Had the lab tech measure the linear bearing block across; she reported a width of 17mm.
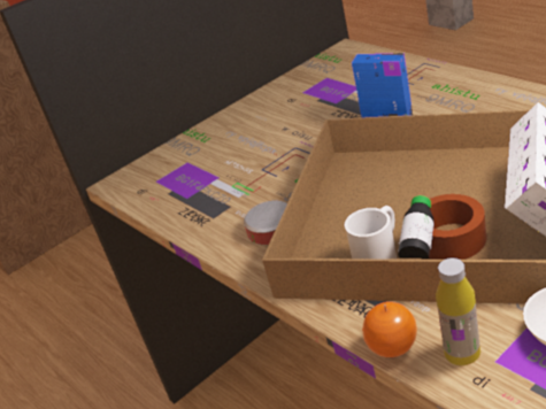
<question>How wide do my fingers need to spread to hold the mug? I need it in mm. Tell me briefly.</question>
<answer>Roughly 65mm.</answer>
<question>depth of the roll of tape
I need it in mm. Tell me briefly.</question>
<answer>The depth is 1126mm.</answer>
